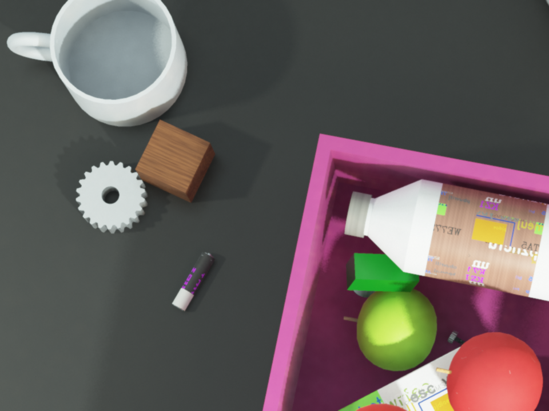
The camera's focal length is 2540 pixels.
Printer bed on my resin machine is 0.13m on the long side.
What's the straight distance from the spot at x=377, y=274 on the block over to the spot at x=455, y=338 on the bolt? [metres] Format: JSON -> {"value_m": 0.1}
